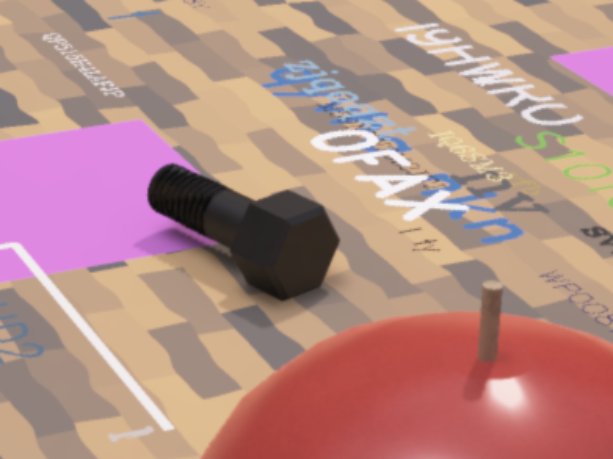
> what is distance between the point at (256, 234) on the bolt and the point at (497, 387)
0.184 m.
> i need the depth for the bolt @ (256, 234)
0.454 m.
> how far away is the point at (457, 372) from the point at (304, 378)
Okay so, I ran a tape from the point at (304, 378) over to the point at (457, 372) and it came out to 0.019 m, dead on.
0.019 m.
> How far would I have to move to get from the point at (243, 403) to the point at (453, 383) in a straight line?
0.03 m.
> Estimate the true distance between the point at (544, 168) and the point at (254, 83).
0.079 m.
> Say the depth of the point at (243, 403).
0.271 m.
